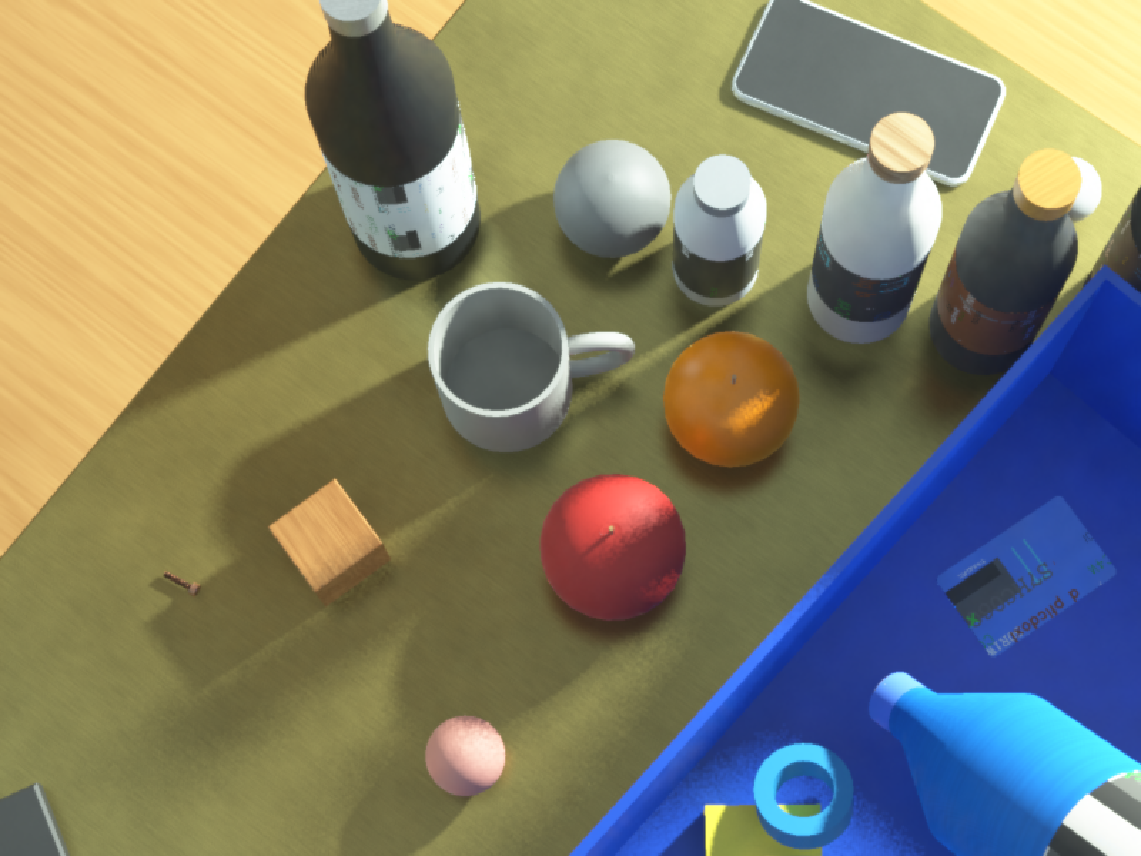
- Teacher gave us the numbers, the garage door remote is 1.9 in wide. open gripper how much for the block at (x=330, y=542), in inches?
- The block at (x=330, y=542) has a width of 1.7 in.
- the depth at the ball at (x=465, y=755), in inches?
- The ball at (x=465, y=755) sits 47.5 in from the camera.
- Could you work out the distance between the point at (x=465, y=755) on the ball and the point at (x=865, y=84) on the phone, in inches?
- The 3D distance between the point at (x=465, y=755) on the ball and the point at (x=865, y=84) on the phone comes to 18 in.
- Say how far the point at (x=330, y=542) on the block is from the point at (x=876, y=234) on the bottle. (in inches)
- The vector from the point at (x=330, y=542) on the block to the point at (x=876, y=234) on the bottle has a length of 13.3 in.
